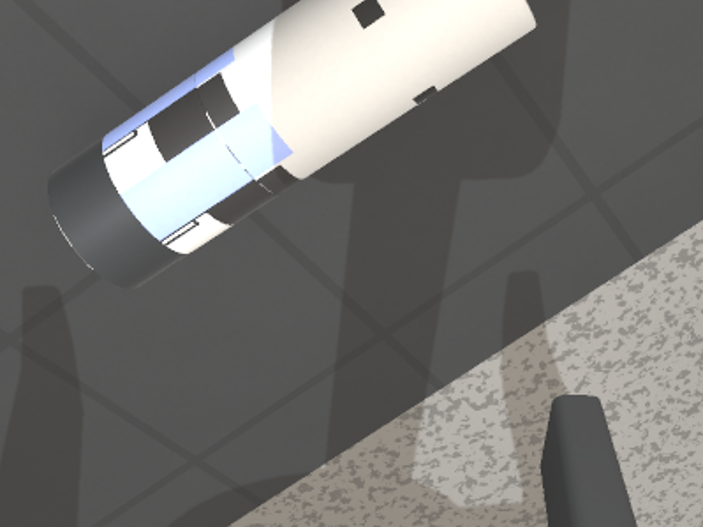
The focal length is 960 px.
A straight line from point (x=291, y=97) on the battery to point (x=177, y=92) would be 0.02 m long.
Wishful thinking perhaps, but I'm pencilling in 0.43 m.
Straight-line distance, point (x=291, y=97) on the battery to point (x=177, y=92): 0.02 m.
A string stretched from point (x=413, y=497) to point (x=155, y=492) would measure 0.06 m.
